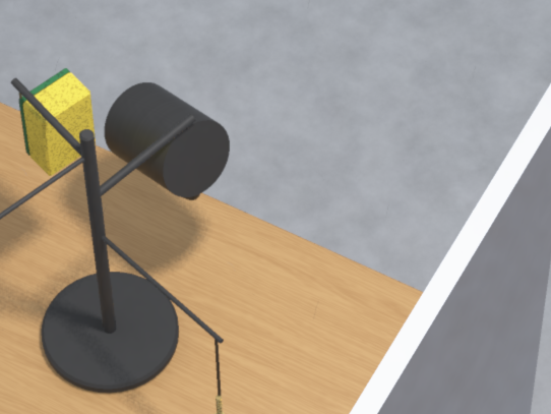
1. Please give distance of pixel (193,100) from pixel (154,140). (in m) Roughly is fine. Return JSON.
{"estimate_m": 1.2}
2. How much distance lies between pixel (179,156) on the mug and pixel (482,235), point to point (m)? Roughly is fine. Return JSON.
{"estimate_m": 0.4}
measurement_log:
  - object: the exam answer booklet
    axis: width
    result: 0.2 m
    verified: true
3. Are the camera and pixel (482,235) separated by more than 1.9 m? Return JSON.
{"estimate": true}
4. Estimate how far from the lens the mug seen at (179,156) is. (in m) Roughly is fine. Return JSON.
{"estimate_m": 2.7}
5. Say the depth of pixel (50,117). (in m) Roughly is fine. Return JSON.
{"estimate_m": 2.6}
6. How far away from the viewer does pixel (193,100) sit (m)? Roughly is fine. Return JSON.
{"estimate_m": 3.9}
